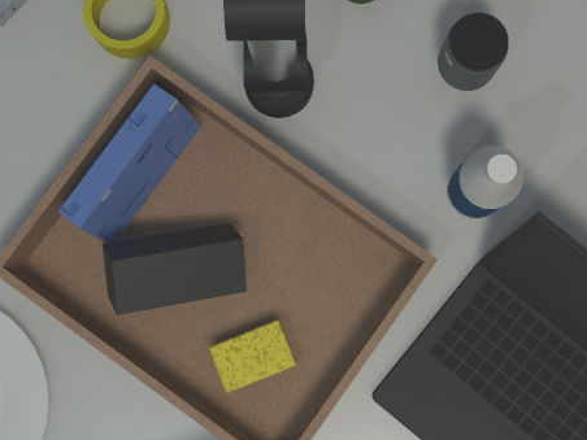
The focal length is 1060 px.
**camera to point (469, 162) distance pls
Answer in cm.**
112.2 centimeters

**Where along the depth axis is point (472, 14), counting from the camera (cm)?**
117.1 centimeters

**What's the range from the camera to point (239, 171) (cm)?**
126.4 centimeters

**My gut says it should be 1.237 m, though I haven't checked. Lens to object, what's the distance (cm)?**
126.4 centimeters

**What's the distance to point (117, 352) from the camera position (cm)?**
117.5 centimeters

